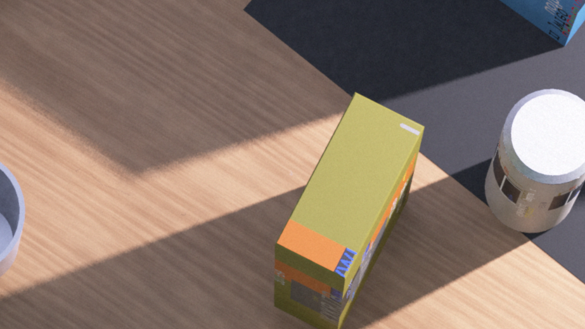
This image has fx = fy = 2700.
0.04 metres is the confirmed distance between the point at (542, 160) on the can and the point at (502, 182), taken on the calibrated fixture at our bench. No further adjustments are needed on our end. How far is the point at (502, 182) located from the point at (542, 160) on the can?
In the real scene, the point at (542, 160) on the can and the point at (502, 182) are separated by 0.04 metres, point to point.
